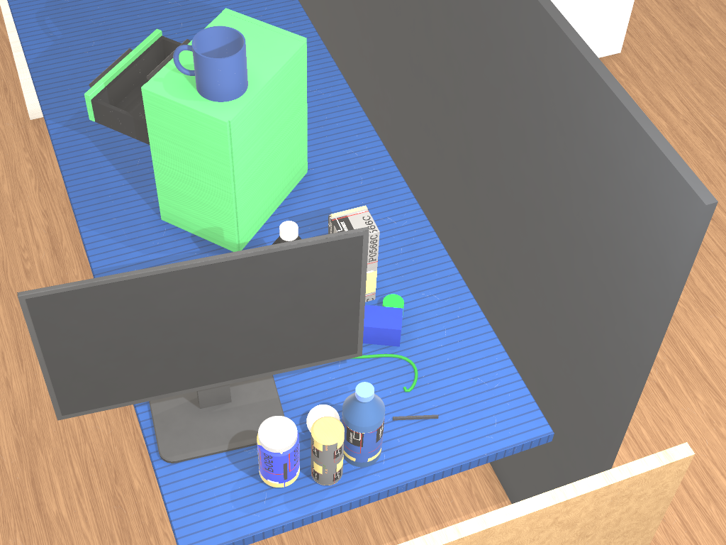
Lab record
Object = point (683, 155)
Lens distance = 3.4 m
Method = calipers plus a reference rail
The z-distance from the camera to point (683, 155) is 3.4 m.
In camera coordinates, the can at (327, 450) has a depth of 1.7 m.
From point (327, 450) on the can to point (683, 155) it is 2.1 m.
